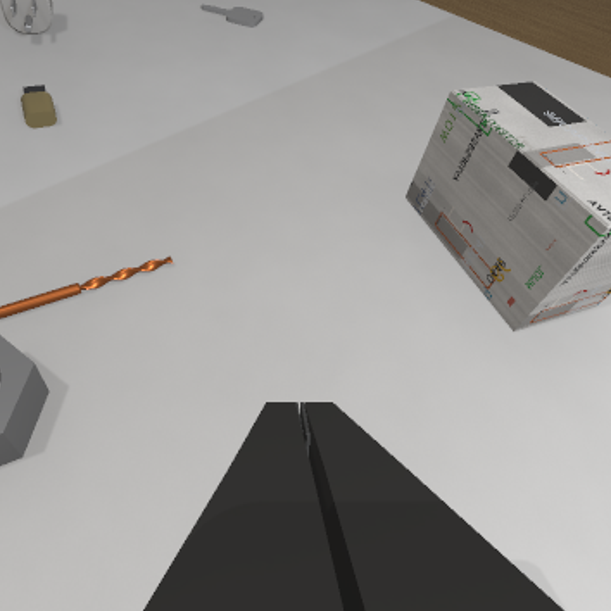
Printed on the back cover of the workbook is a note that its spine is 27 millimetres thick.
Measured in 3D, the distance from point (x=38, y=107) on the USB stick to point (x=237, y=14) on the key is 202 millimetres.
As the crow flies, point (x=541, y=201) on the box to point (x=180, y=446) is 156 millimetres.
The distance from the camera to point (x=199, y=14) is 356 millimetres.
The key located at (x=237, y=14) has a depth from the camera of 357 millimetres.
